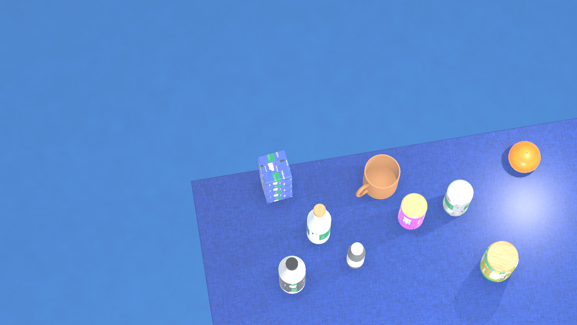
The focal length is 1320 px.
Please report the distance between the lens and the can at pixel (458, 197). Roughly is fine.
about 11 ft
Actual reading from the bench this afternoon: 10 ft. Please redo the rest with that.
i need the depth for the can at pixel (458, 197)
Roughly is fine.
10 ft
